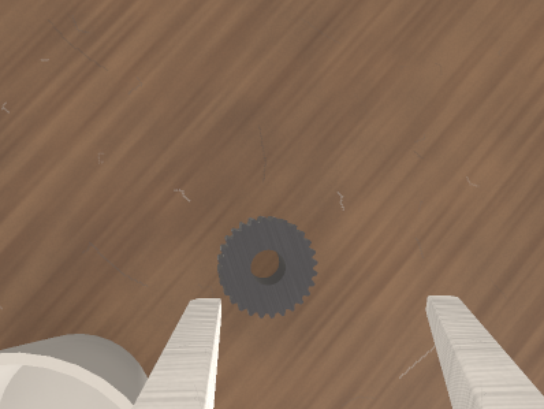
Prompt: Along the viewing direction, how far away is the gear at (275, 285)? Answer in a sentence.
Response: The gear at (275, 285) is at a depth of 8.9 inches.

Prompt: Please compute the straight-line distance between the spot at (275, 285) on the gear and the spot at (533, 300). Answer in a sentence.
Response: In the real scene, the spot at (275, 285) on the gear and the spot at (533, 300) are separated by 4.6 inches, point to point.

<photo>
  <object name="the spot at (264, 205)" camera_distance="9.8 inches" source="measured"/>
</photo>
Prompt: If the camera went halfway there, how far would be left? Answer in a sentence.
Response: That would be 4.9 inches.

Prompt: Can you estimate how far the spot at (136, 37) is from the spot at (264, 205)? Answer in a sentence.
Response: The 3D distance between the spot at (264, 205) and the spot at (136, 37) comes to 3.4 inches.

